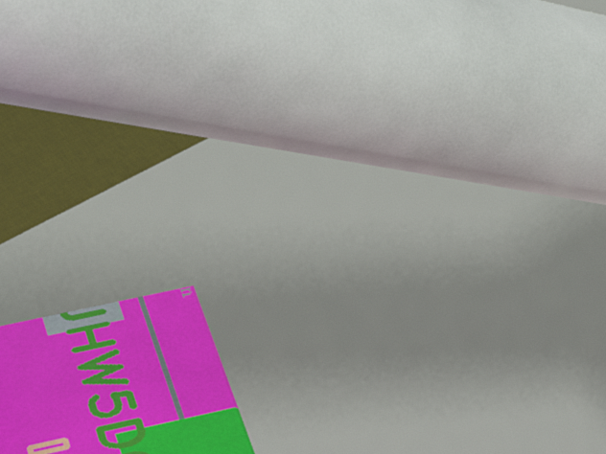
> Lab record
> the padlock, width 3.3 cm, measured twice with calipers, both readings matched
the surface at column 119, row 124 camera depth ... 220 cm
